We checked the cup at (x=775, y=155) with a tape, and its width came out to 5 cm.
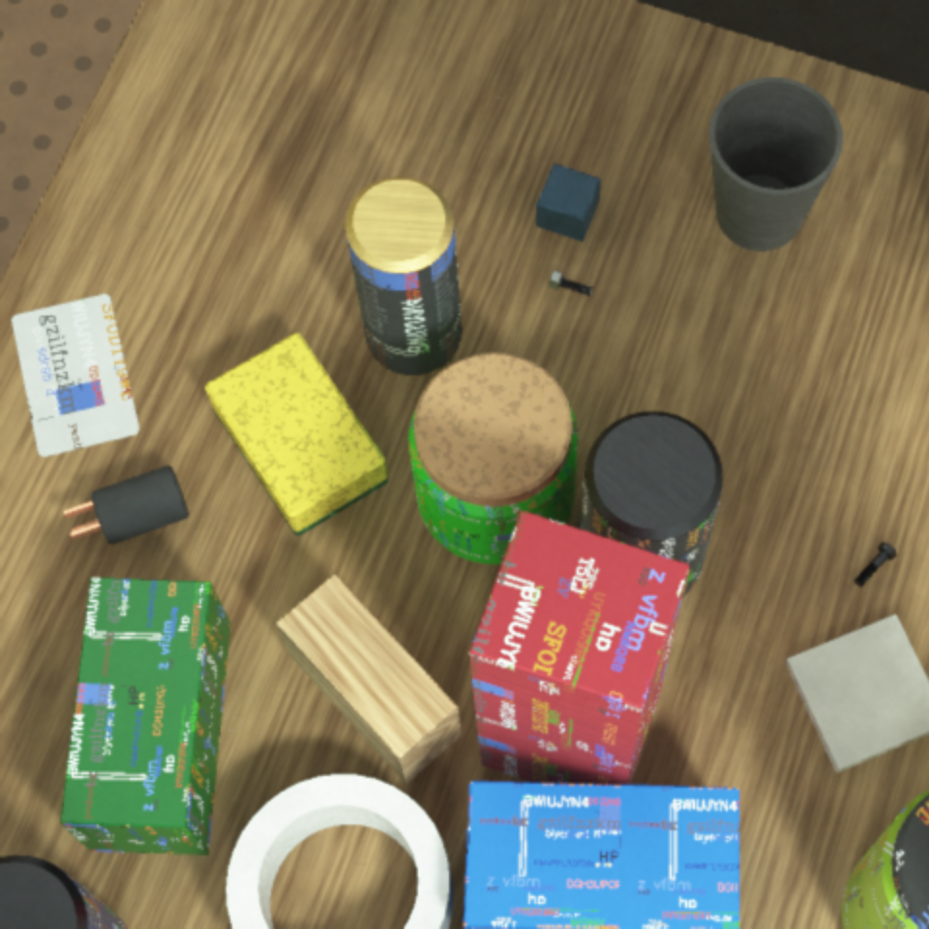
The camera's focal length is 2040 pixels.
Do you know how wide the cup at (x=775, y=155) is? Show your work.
True size = 5.0 cm (from the question)
Answer: 5.0 cm
